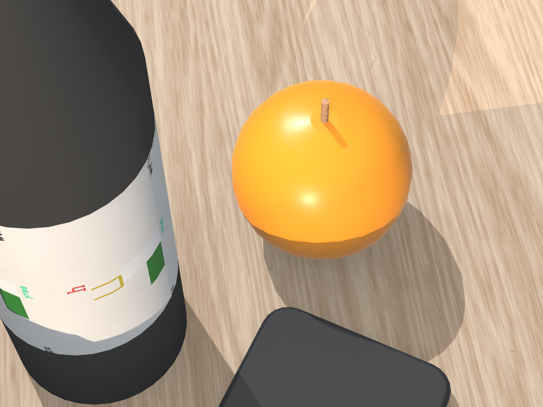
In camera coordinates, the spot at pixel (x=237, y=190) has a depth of 0.372 m.
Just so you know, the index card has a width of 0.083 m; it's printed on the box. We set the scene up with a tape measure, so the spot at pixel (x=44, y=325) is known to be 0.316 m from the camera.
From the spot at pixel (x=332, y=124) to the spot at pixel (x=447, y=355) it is 0.091 m.
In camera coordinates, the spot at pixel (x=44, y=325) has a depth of 0.316 m.
